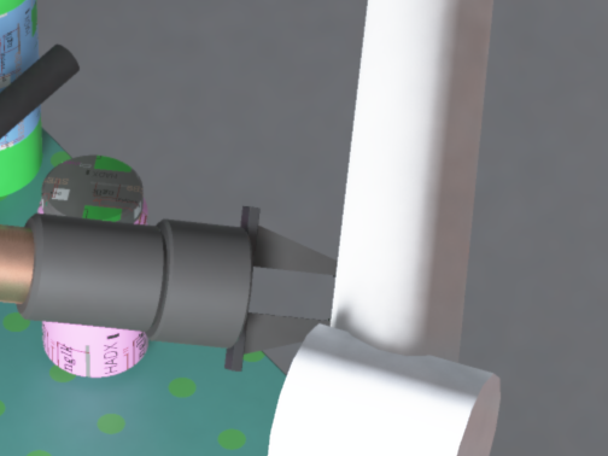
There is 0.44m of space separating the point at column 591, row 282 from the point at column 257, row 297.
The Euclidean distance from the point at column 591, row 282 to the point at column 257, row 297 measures 0.44m.
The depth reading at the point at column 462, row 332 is 5.23m.
